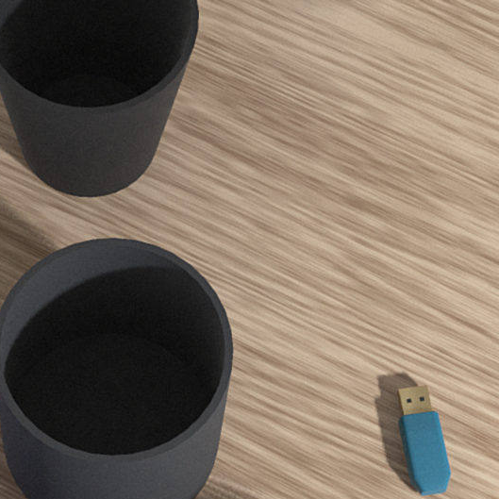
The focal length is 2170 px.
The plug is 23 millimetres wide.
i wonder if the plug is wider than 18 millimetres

Yep.

